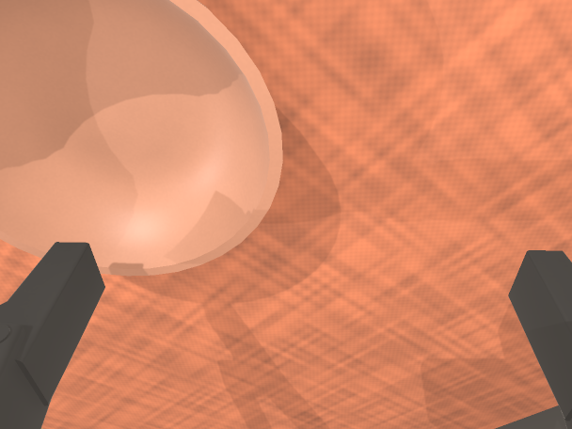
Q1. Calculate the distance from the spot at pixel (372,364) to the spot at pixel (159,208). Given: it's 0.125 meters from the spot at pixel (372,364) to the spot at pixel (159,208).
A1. 0.125 meters

